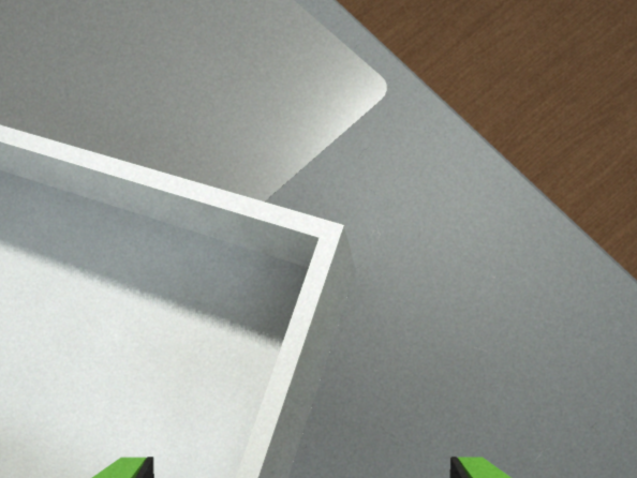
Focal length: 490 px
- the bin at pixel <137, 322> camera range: 7.9 inches
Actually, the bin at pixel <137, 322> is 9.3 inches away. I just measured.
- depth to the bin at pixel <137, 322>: 9.3 inches
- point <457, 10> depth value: 49.6 inches
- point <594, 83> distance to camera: 45.8 inches
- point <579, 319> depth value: 8.5 inches
